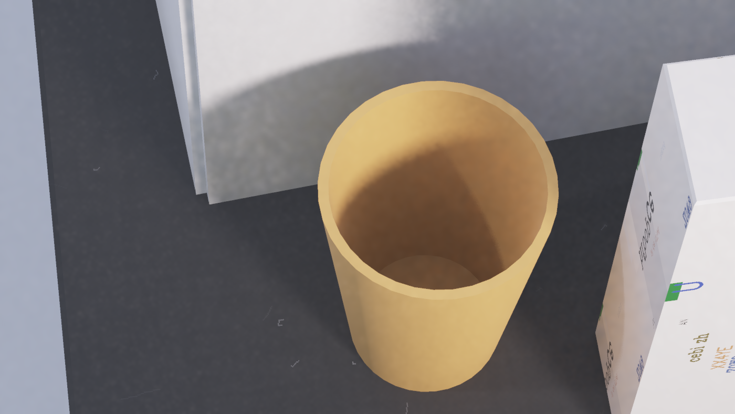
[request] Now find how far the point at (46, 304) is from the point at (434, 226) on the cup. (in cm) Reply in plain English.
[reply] Straight line: 81.8 centimetres.
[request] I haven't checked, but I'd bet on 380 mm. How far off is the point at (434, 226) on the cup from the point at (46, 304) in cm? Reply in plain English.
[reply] I get 81.8 centimetres.
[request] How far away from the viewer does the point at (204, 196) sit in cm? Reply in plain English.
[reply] It's 89.1 centimetres away.
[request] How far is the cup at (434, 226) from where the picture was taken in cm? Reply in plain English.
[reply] It's 86.3 centimetres away.
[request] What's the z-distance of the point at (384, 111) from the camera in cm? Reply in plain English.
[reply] That's 79.8 centimetres.
